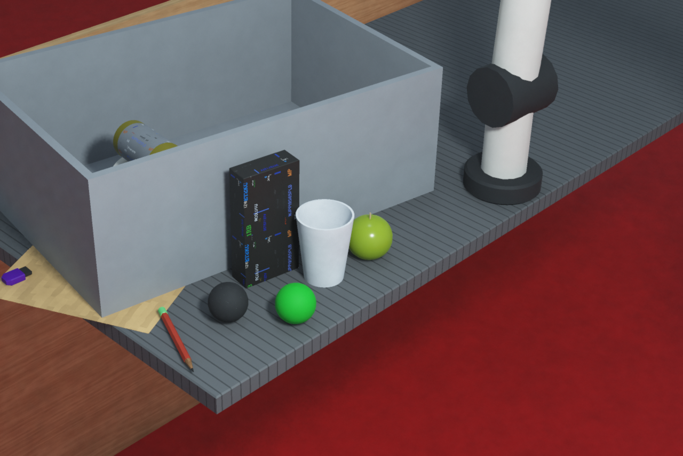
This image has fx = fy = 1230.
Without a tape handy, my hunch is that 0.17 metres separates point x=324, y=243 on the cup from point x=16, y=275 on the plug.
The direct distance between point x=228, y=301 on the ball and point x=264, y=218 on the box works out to 0.14 metres.
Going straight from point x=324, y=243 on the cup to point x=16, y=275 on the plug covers 0.44 metres.
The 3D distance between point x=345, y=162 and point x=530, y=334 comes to 1.46 metres.
